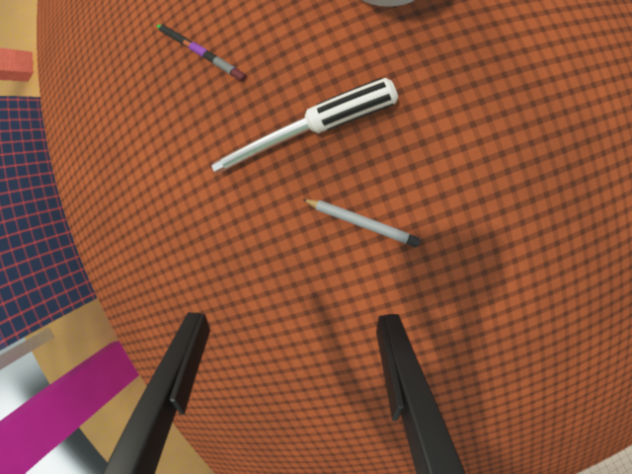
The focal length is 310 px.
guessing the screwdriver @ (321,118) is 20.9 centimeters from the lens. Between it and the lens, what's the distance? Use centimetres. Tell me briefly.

Looks like 19 centimeters.

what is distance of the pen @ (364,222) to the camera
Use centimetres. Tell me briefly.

I'd say 21 centimeters.

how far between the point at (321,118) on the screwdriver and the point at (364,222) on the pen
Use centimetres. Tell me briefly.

The distance is about 7.6 centimeters.

